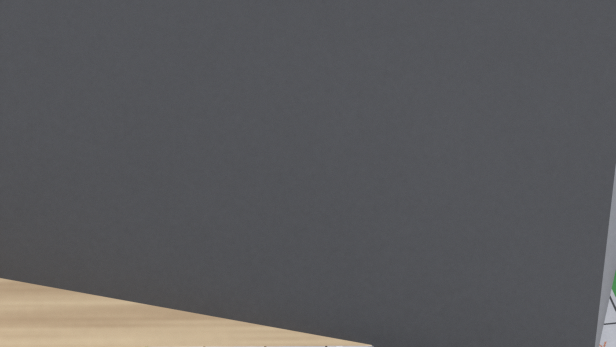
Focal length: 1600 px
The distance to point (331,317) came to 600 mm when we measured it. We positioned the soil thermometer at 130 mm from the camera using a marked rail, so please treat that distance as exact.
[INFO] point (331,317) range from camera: 600 mm.
